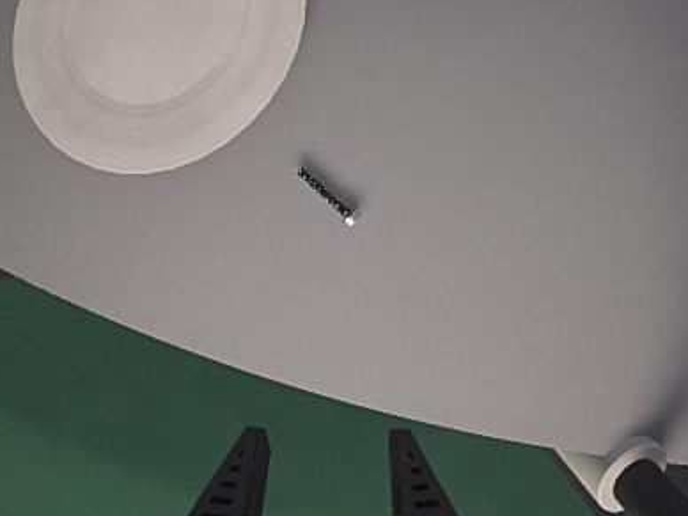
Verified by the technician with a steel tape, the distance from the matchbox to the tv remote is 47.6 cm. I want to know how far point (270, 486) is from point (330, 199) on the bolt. 47.7 cm
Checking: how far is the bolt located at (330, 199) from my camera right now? 34.9 cm
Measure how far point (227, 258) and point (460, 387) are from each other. 21.9 cm
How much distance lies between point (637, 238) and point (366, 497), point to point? 54.1 cm
